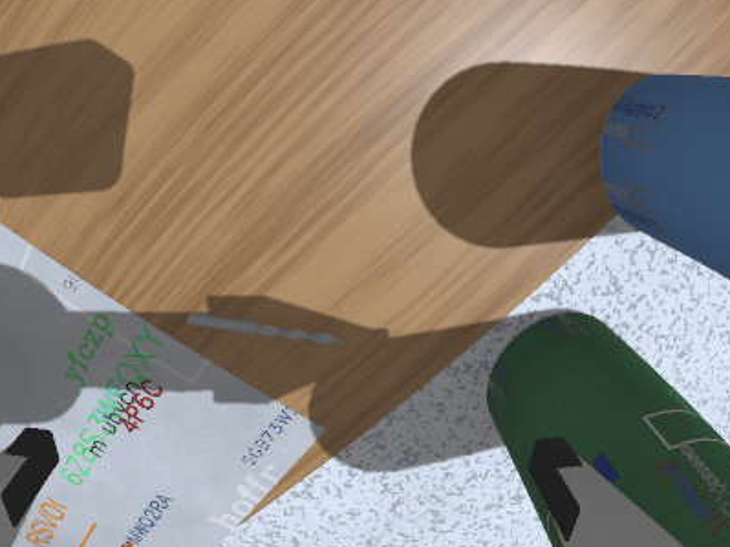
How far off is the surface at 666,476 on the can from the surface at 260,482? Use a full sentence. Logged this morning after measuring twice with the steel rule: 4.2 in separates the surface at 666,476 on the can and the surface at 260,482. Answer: The segment joining the surface at 666,476 on the can and the surface at 260,482 has a length of 4.2 in.
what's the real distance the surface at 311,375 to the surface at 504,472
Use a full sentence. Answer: Measured in 3D, the distance from the surface at 311,375 to the surface at 504,472 is 2.6 in.
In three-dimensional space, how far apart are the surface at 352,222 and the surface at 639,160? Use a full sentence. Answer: As the crow flies, the surface at 352,222 to the surface at 639,160 is 2.5 in.
